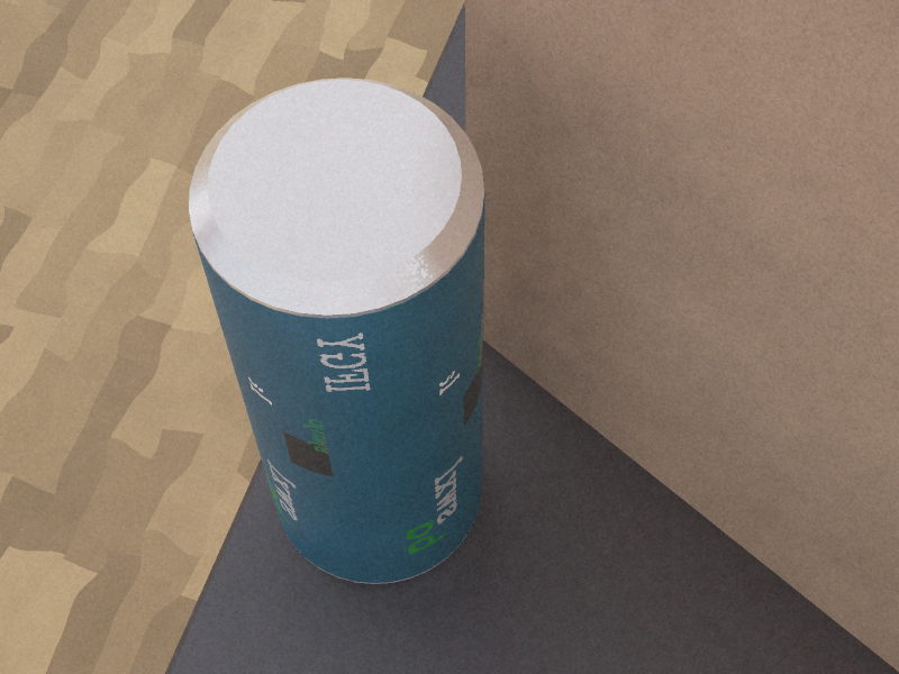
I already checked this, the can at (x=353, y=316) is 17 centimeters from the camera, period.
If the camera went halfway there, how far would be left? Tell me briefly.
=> Going by the figure you gave, it's 8.5 centimeters.
